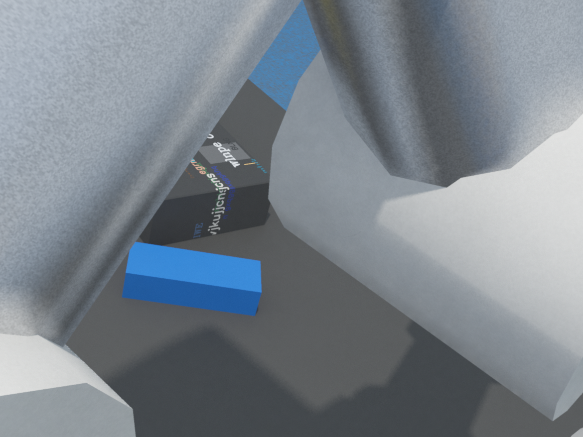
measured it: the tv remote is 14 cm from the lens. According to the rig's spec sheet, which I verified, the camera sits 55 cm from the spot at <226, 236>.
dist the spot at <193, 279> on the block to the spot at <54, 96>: 36 cm
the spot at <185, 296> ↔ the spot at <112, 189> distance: 35 cm
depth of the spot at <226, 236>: 55 cm
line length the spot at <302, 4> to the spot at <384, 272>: 338 cm
